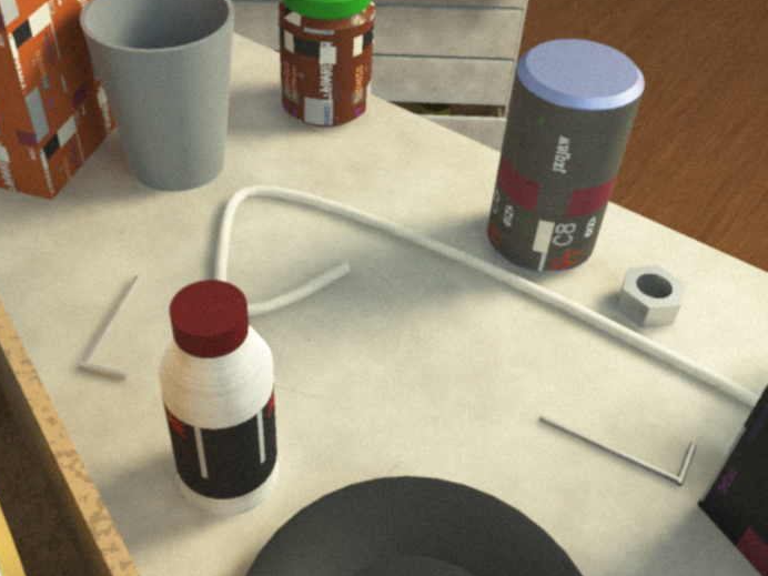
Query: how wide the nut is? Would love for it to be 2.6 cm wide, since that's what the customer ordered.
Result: 3.2 cm
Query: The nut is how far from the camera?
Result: 50.1 cm
